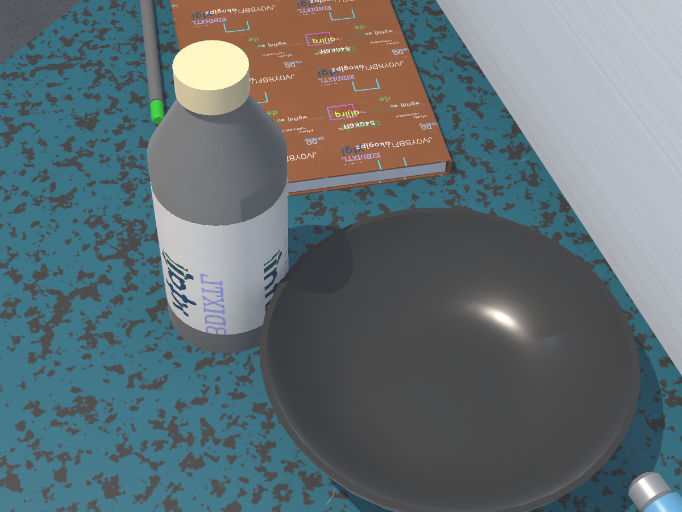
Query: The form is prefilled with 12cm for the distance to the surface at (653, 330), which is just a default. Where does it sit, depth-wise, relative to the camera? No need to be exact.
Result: The surface at (653, 330) sits about 57cm away.
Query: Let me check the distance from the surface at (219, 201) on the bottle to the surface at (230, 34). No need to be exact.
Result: Around 24cm, point to point.
